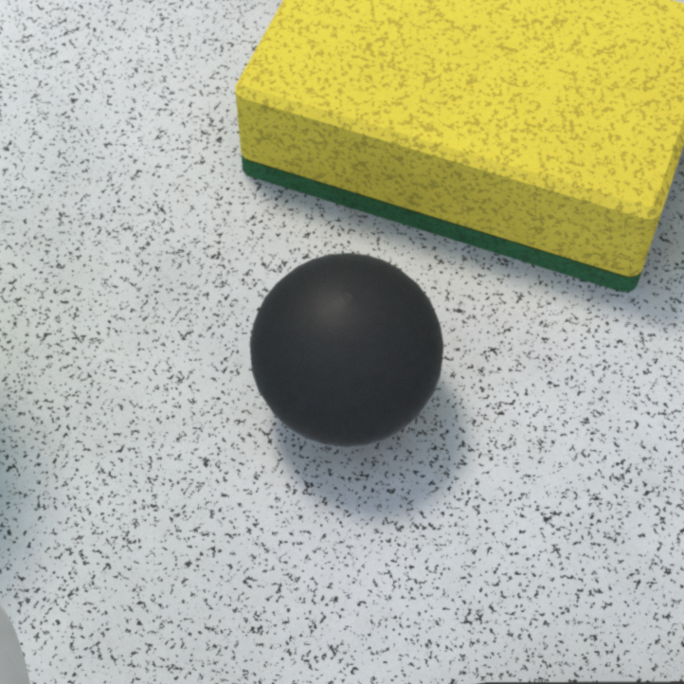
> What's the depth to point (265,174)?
35.7 cm.
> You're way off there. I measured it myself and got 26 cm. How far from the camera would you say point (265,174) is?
26 cm.
